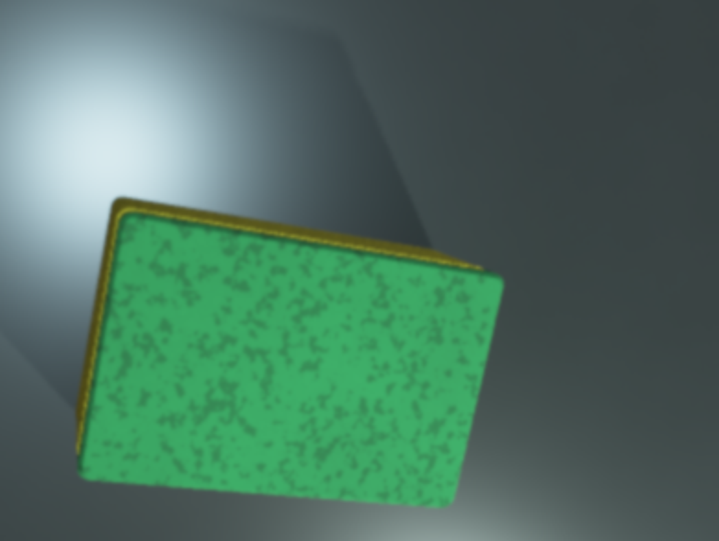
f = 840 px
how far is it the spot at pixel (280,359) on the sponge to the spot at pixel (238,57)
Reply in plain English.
They're about 7.6cm apart.
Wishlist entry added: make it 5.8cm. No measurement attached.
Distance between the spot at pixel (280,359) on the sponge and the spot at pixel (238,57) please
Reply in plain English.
~7.6cm
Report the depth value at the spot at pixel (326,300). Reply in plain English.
18.1cm or so.
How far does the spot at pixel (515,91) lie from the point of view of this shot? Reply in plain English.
Around 22.9cm.
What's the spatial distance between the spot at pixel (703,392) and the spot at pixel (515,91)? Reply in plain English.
That's roughly 11.4cm.
